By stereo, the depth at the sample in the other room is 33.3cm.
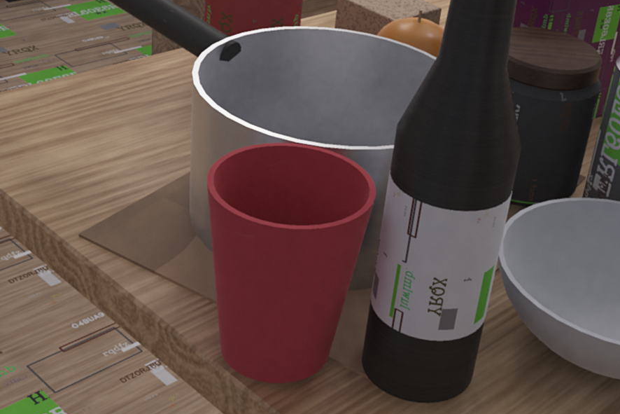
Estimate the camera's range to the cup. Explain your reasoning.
True size ≈ 6.9 cm
Edge pixels: (214, 268), (356, 256)
Apparent size = √((356 - 214)² + (268 - 256)²) = 143 px
Focal length ≈ 1070 px
Distance from the camera = focal length × true size / apparent size = 1070 × 6.9 / 143 = 51.6 cm
